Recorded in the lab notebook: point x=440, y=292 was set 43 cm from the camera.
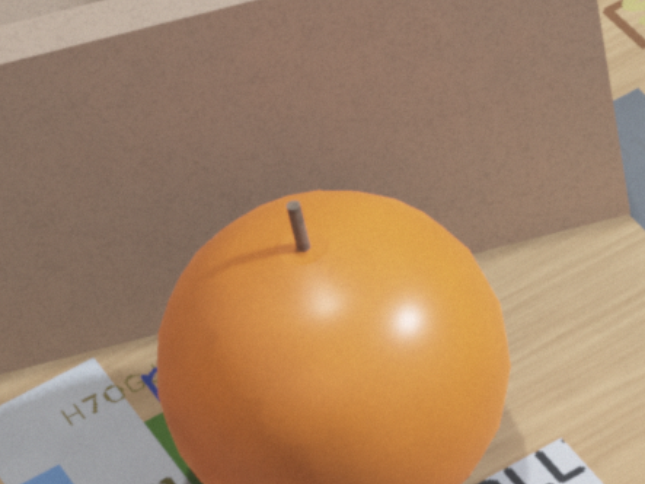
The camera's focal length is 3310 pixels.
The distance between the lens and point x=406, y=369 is 42.4 cm.
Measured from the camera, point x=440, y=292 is 43 cm away.
